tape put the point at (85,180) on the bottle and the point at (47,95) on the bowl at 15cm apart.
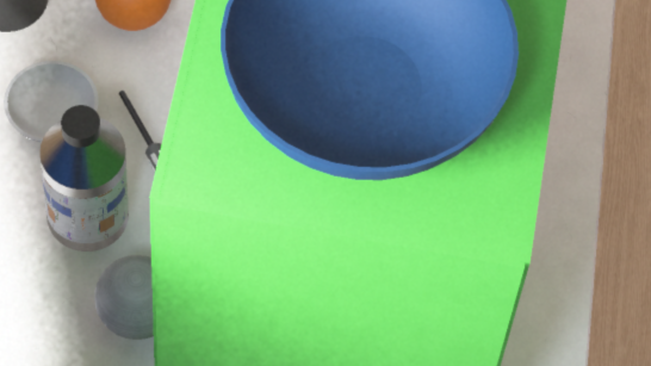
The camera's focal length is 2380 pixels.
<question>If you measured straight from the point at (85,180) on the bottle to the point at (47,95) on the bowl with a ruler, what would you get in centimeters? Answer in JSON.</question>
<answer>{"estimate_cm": 15}</answer>
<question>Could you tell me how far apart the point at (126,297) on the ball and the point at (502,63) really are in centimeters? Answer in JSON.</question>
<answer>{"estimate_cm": 38}</answer>
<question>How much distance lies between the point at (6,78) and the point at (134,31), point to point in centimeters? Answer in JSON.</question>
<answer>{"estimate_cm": 10}</answer>
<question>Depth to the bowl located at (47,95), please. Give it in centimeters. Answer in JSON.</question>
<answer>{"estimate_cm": 164}</answer>
